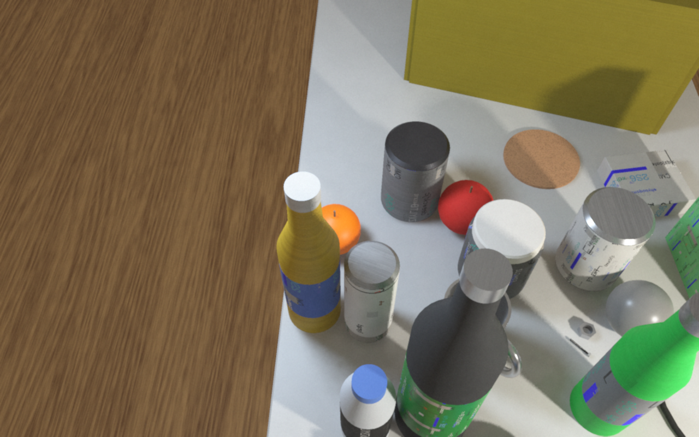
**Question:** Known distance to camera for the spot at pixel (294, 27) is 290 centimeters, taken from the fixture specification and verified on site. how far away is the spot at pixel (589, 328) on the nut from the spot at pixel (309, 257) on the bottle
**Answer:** The vector from the spot at pixel (309, 257) on the bottle to the spot at pixel (589, 328) on the nut has a length of 46 centimeters.

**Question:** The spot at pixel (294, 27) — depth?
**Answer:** The depth of the spot at pixel (294, 27) is 290 centimeters.

